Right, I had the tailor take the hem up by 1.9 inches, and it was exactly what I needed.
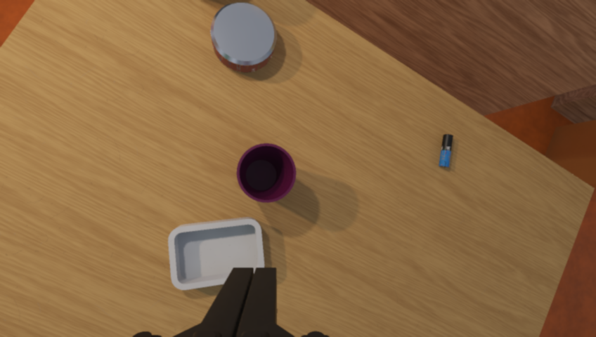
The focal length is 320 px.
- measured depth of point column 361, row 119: 18.6 inches
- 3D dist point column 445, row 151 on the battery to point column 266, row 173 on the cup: 10.8 inches
